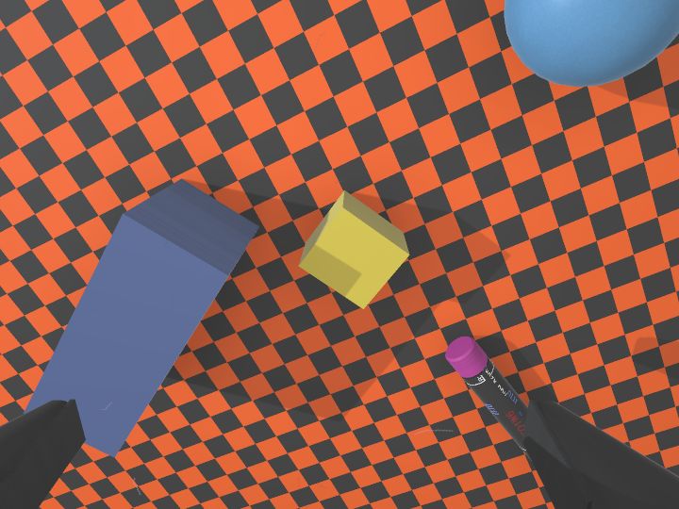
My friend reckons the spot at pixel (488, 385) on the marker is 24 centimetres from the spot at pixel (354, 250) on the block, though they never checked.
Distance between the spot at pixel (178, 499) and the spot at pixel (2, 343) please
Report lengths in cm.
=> About 14 centimetres
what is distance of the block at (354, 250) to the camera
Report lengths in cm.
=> About 19 centimetres
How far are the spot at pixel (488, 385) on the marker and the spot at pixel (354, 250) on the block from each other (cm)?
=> About 10 centimetres
